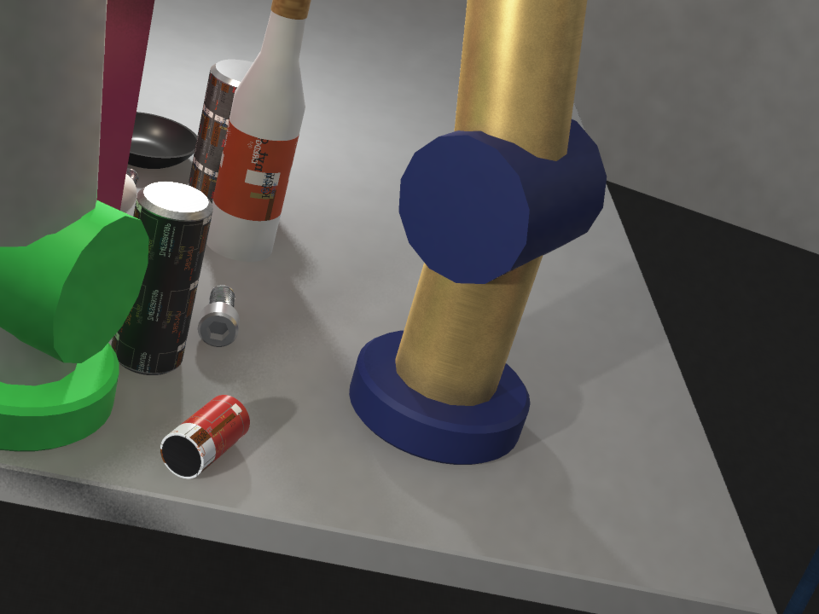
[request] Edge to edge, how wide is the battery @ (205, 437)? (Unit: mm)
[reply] 32 millimeters wide.
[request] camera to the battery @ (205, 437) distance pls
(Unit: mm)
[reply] Roughly 853 millimeters.
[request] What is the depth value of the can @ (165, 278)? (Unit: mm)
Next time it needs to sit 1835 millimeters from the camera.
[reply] Looks like 910 millimeters.
